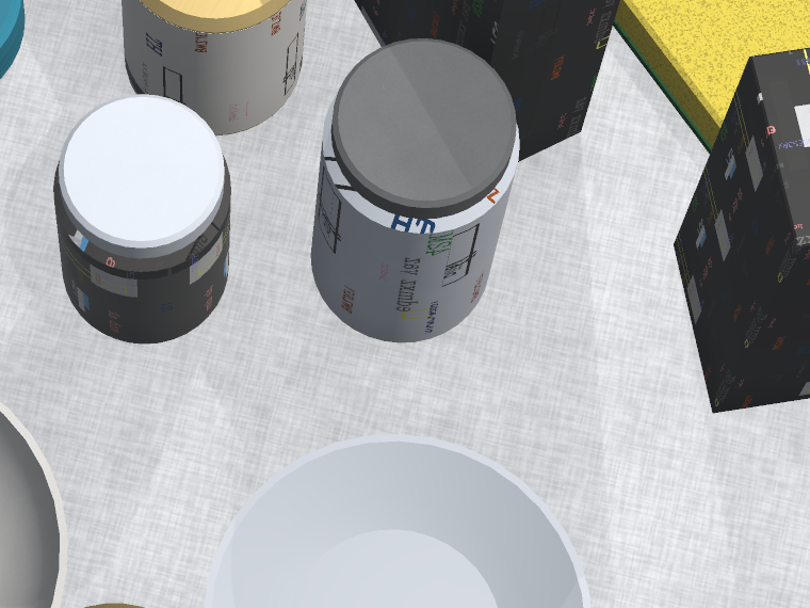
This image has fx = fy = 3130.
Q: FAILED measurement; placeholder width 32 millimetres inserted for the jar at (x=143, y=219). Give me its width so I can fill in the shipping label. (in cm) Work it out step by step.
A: Distance ≈ 118.3 cm
Endpoints: (57, 219), (229, 219)
Apparent span = 229 − 57 = 172 px
Real span = distance × apparent span ÷ focal length = 118.3 × 172 ÷ 3130 = 6.5 cm
